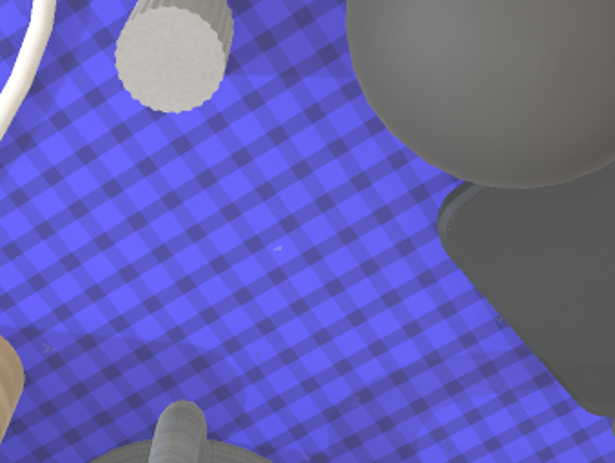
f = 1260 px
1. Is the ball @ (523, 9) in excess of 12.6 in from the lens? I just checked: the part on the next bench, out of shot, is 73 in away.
No
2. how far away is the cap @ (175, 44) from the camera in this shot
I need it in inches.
~9.9 in
